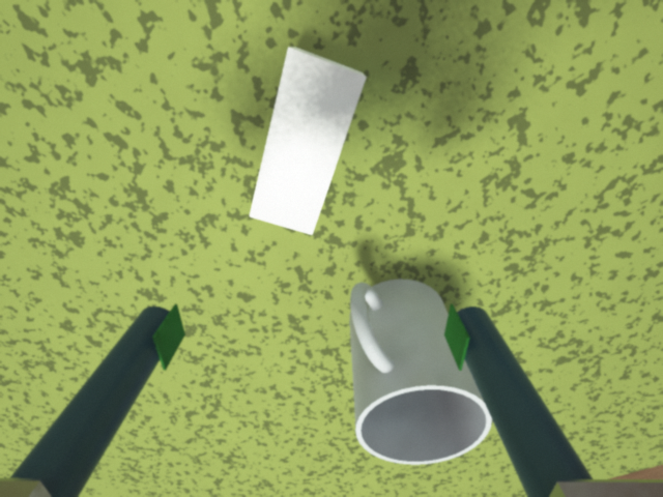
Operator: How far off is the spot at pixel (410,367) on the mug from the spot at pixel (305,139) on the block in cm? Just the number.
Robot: 14.4
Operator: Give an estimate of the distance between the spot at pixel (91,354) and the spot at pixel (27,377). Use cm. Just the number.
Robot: 8.4
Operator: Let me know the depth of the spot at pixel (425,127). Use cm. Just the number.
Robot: 21.2
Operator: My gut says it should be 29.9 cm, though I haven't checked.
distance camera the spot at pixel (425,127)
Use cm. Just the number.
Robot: 21.2
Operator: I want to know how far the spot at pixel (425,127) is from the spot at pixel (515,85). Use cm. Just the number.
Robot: 5.6
